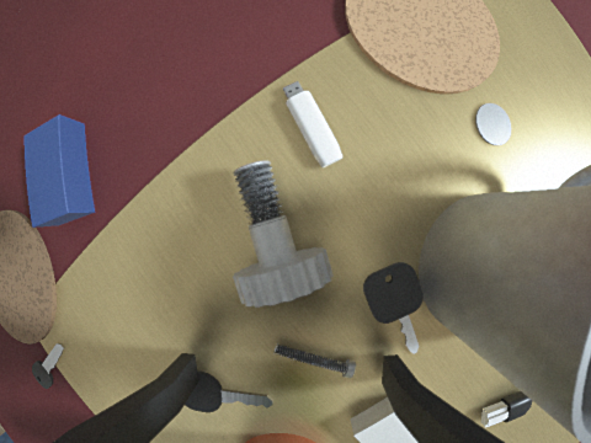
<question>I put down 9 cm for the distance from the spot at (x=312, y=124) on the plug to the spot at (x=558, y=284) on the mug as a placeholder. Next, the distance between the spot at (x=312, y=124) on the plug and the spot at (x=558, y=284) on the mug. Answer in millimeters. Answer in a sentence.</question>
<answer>My estimate is 110 mm.</answer>
